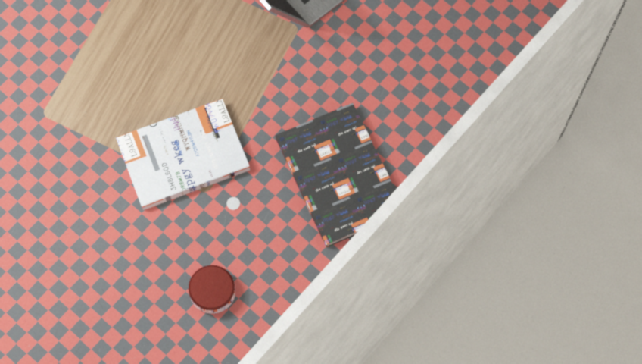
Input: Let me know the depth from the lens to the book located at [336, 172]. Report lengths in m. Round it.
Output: 2.5
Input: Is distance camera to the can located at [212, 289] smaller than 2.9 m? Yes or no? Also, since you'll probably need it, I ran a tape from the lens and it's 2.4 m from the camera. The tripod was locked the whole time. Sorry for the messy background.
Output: yes
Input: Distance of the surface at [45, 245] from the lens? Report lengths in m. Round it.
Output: 2.5
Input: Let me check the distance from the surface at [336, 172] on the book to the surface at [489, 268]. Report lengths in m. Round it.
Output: 0.9
